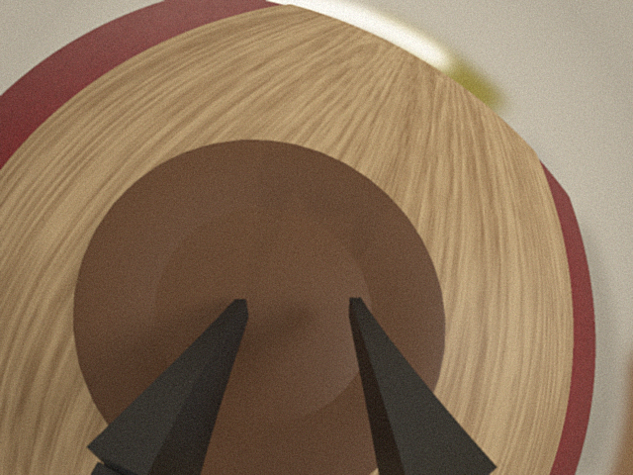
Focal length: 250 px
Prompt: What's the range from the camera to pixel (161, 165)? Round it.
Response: about 14 centimetres

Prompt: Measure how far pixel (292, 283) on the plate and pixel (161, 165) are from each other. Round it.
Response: about 12 centimetres

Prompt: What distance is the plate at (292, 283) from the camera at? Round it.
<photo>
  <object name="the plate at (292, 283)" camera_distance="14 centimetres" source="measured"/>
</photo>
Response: 14 centimetres

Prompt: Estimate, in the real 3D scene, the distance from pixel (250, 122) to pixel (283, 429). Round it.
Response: about 22 centimetres

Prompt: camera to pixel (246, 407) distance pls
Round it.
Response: about 10 centimetres

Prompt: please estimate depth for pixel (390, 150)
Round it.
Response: about 22 centimetres

